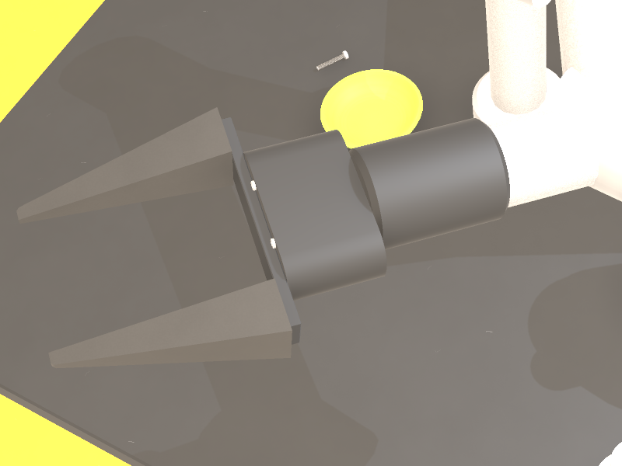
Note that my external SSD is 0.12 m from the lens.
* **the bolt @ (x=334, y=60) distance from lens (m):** 1.036
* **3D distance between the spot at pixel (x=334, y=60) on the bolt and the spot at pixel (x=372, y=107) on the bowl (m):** 0.069
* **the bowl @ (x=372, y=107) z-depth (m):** 0.998
